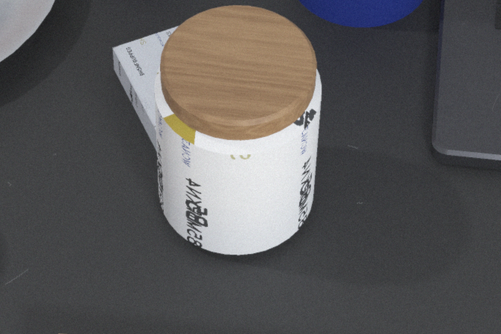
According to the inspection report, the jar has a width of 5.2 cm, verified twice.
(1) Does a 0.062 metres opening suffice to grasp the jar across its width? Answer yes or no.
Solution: Yes.
